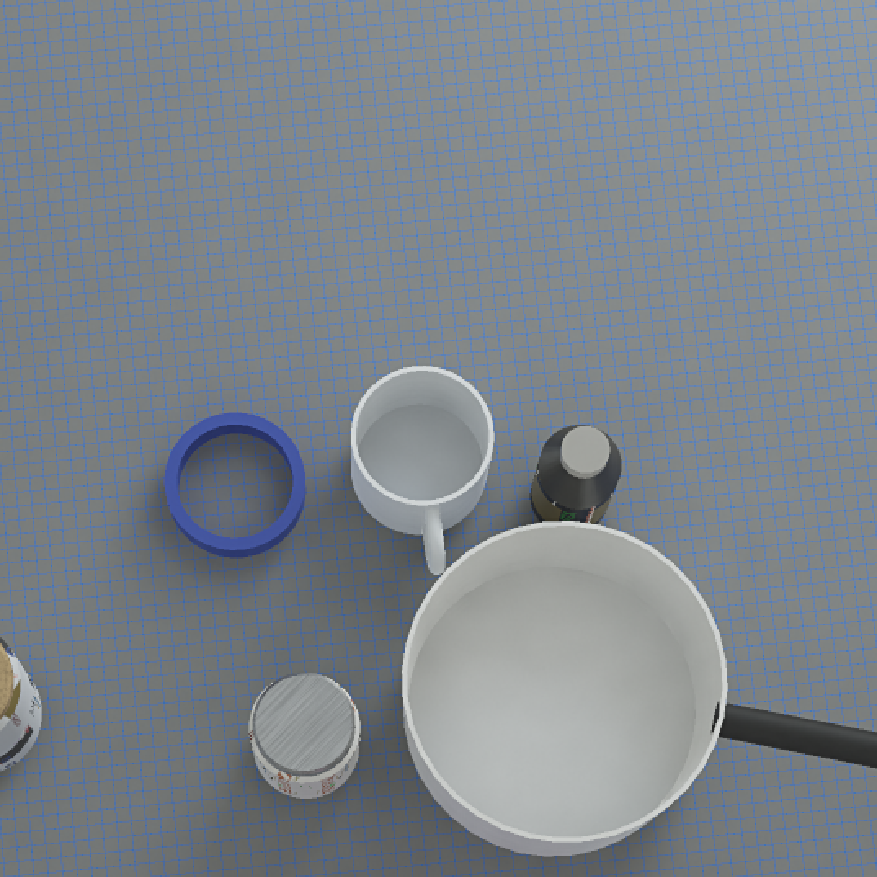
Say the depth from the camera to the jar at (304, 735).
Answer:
1.73 meters
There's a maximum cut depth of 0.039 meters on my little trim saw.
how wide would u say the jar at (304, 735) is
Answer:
0.07 meters
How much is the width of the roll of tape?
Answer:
0.09 meters
